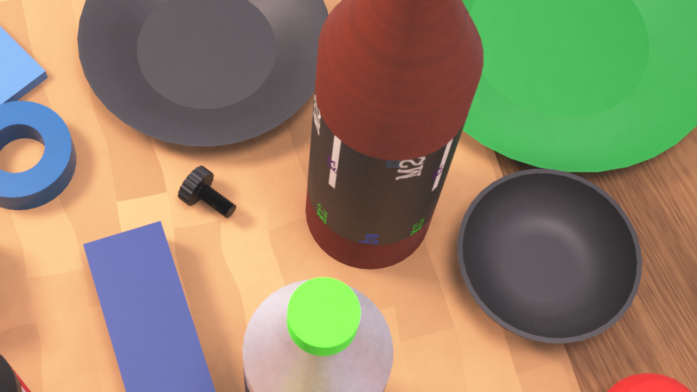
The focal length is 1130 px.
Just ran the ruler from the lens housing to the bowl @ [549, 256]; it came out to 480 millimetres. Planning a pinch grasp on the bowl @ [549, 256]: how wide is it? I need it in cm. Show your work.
Distance: about 48.0 cm (given)
Edges: (458, 256), (641, 256)
Size in pixels = 641 - 458 = 183 px
Real size = distance * size in pixels / focal length = 48.0 * 183 / 1130 = 7.8 cm
